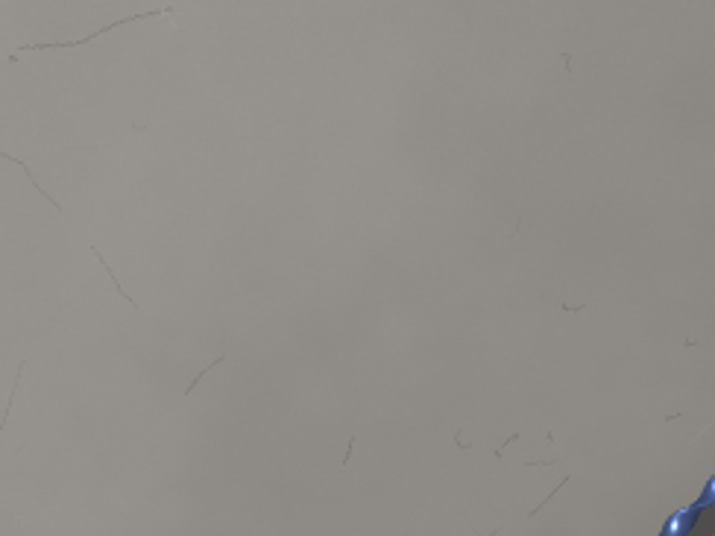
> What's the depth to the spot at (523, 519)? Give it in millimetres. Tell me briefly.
Estimated at 244 mm.
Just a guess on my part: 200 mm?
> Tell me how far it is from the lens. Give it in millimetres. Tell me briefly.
244 mm from the camera.
